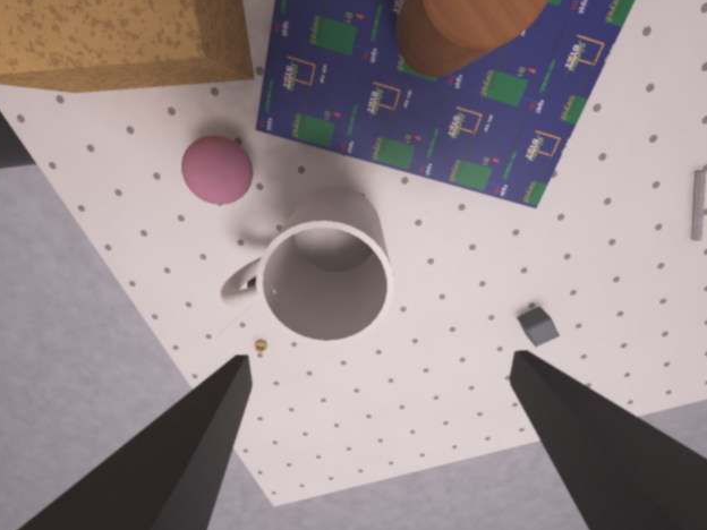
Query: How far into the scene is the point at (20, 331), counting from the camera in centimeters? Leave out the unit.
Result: 138.1
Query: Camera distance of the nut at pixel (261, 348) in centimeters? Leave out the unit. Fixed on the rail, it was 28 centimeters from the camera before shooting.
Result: 28
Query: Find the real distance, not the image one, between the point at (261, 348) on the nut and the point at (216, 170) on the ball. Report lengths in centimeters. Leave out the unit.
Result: 14.8
